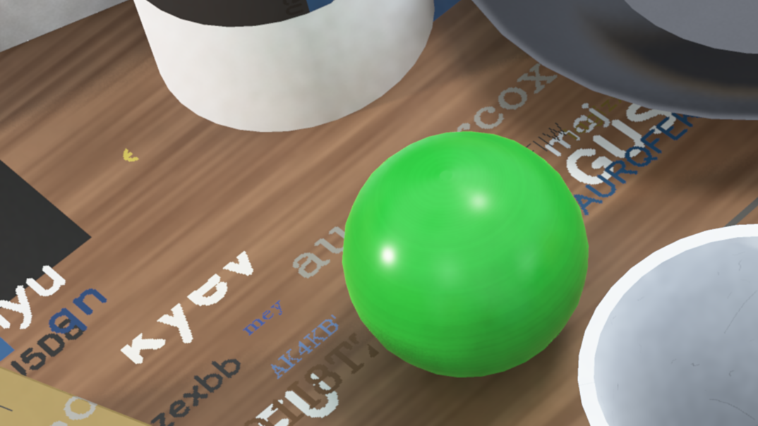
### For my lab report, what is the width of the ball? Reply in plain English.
Roughly 56 mm.

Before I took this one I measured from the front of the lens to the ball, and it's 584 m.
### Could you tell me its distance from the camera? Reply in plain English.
It looks closer to 584 mm, so I'd double-check that 584 m.

